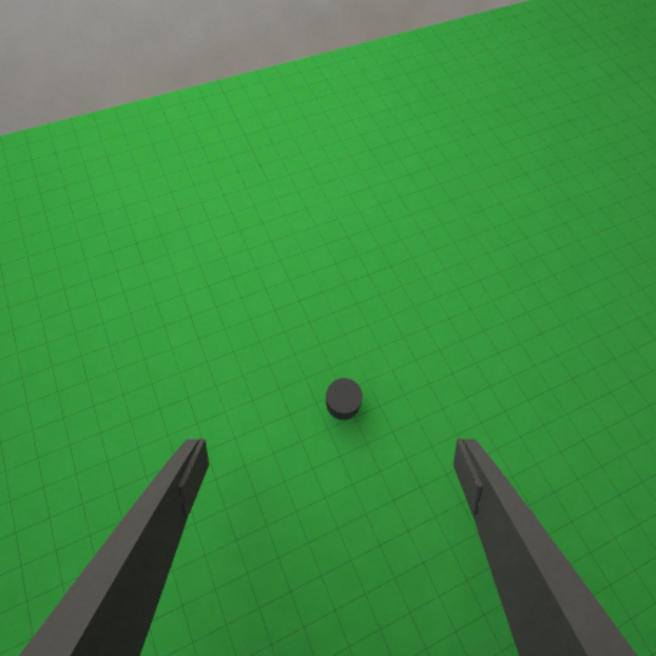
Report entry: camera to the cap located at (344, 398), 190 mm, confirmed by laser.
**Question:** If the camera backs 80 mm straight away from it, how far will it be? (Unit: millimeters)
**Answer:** 270 mm

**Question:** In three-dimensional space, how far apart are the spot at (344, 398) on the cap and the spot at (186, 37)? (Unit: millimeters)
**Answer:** roughly 431 mm

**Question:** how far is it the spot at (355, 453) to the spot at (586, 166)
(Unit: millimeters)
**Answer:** roughly 234 mm

